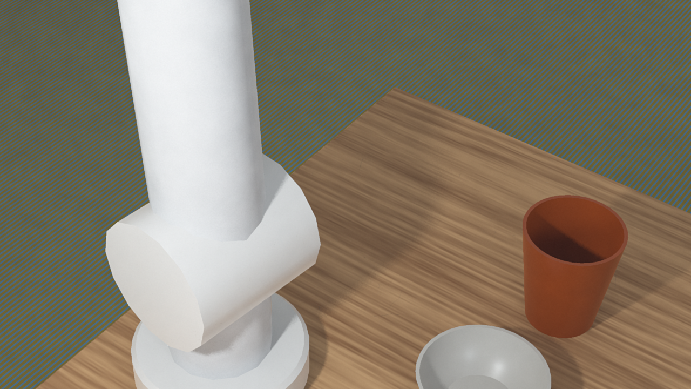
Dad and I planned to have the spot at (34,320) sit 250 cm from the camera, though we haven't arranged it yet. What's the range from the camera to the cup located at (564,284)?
Its depth is about 98 cm.

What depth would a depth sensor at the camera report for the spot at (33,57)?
I'd say 290 cm.

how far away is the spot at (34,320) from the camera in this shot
I'd estimate 226.4 cm.

